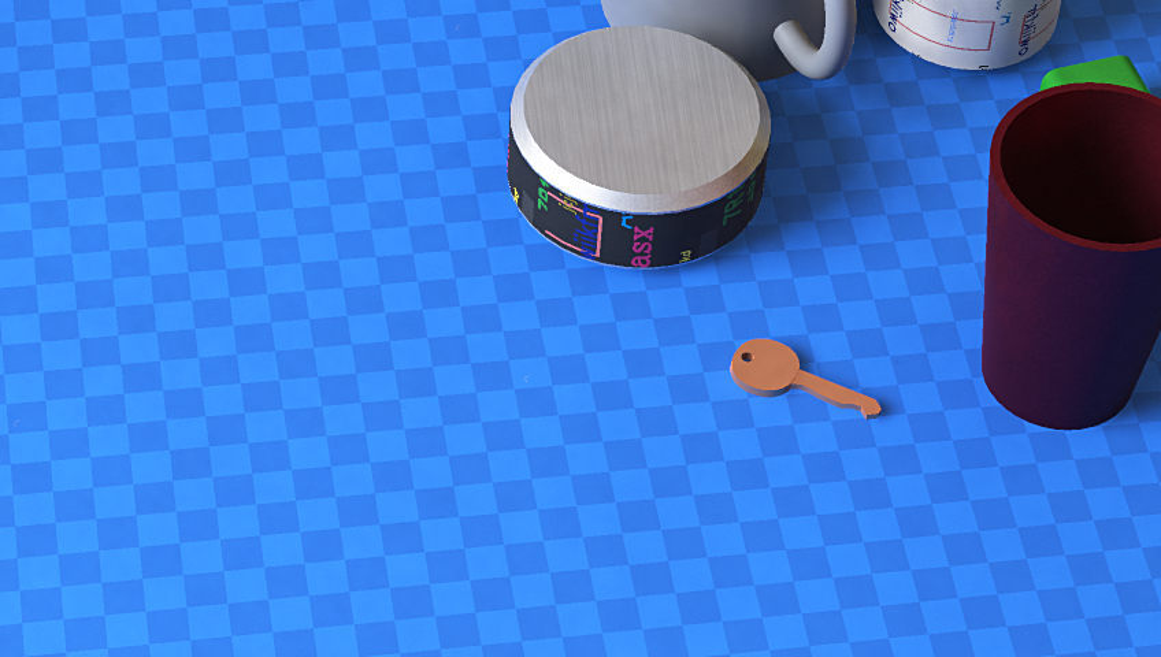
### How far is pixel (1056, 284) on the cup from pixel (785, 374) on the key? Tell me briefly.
Close to 4.1 inches.

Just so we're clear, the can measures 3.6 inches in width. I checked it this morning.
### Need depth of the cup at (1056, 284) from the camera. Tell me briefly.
The camera is 45.7 inches from the cup at (1056, 284).

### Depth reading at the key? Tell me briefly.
That's 48.4 inches.

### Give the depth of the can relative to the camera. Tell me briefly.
It's 49.2 inches away.

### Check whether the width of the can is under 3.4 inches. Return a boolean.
False

